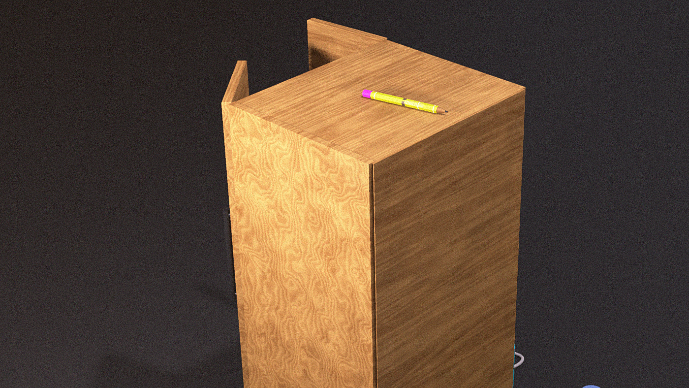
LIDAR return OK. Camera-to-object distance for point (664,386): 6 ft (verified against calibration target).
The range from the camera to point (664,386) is 6 ft.
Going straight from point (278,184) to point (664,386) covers 2 ft.
